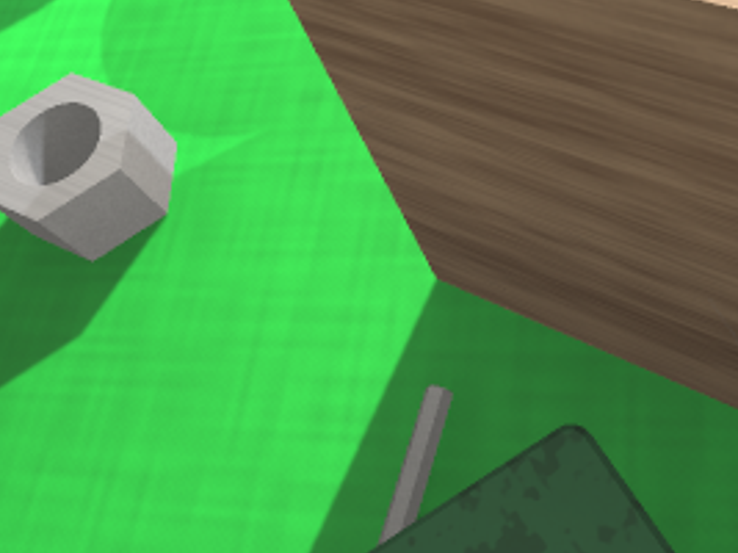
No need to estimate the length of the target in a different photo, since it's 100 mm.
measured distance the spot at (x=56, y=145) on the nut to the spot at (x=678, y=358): 138 mm
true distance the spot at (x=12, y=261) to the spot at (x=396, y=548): 124 mm
